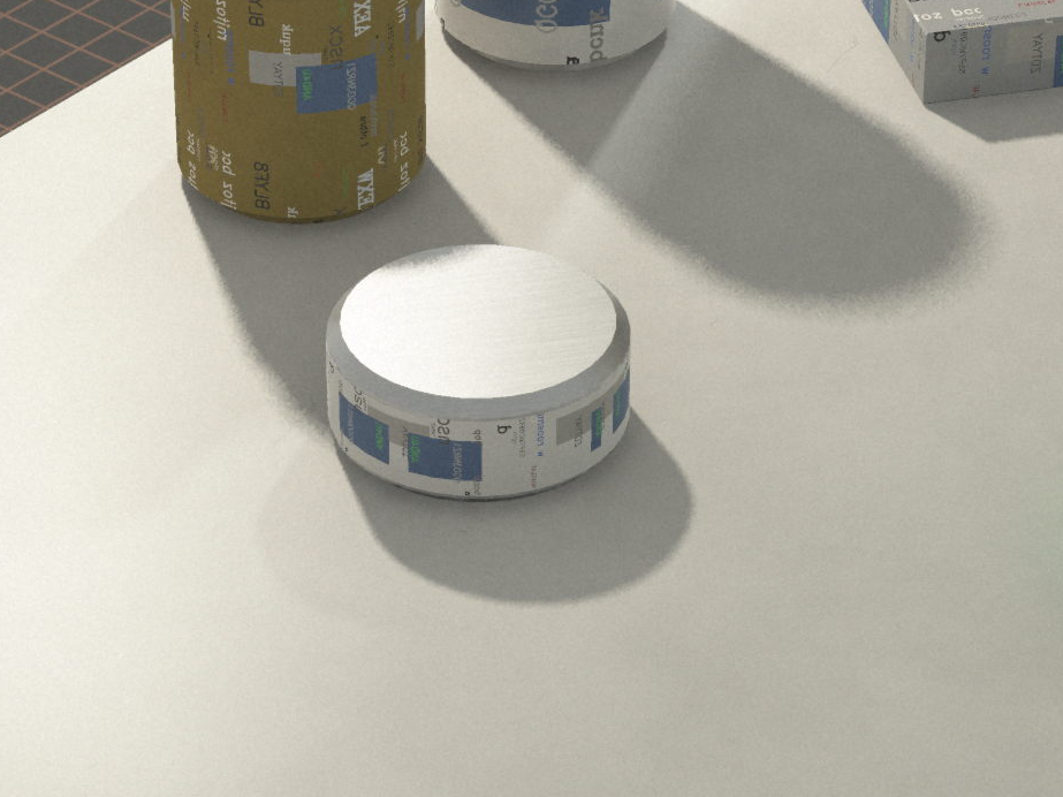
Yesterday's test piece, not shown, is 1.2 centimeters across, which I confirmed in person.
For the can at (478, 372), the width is 8 centimeters.
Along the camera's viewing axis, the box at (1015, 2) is 155 centimeters out.
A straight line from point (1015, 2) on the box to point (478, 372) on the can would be 27 centimeters long.
